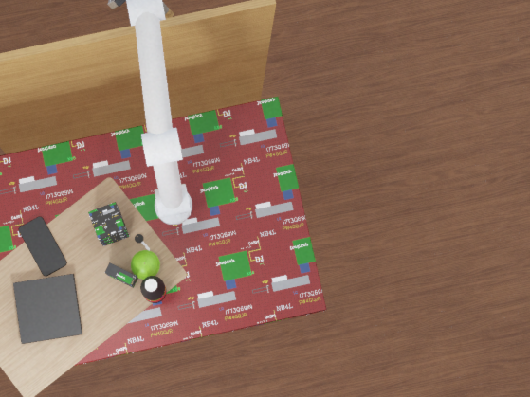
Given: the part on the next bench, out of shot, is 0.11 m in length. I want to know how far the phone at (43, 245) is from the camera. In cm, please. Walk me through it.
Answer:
Physical size ≈ 14.1 cm
Edges: (29, 222), (56, 270)
Size in the image = √((56 − 29)² + (270 − 222)²) = 55 px
Focal length ≈ 1530 px
Distance from the camera = focal length × physical size / size in the image = 1530 × 14.1 / 55 = 392.2 cm
